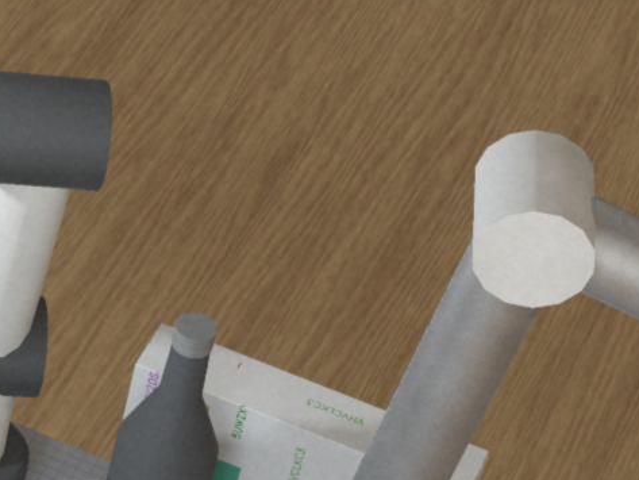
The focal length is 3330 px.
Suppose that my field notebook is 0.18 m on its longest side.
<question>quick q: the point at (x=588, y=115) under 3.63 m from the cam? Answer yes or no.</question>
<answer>No.</answer>
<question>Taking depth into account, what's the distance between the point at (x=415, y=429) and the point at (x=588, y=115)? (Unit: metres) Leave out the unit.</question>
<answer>2.2</answer>
